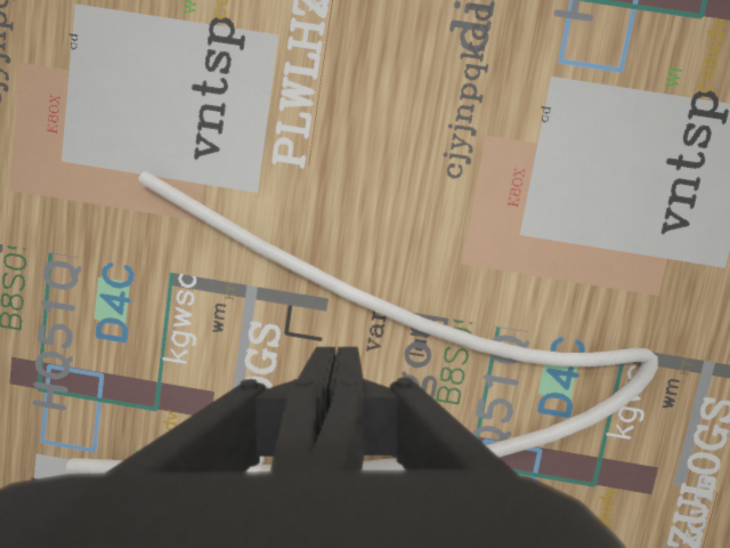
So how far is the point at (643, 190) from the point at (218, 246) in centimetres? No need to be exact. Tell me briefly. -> I get 19 centimeters.
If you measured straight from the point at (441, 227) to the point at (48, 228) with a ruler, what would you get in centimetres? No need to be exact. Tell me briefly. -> Close to 18 centimeters.
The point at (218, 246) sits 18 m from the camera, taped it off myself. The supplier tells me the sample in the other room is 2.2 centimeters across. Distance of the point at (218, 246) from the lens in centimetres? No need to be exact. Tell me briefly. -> About 18 centimeters, going by the photo. Is 18 m a typo?
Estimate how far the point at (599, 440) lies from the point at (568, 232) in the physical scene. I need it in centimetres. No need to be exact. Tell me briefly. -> Straight line: 9 centimeters.
